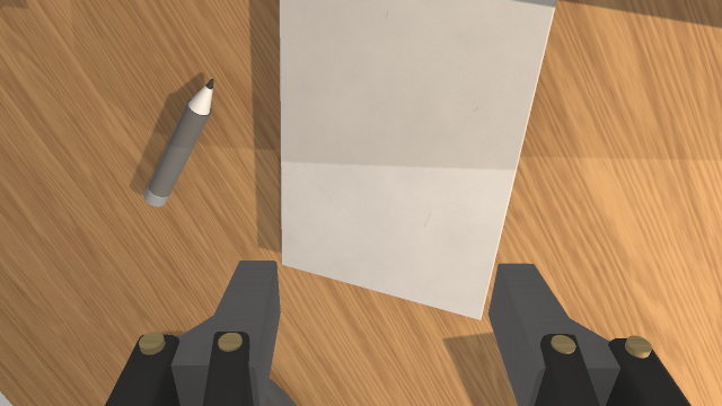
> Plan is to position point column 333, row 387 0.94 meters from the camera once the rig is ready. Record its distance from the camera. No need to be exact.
Around 0.49 meters
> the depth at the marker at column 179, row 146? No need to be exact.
Around 0.4 meters
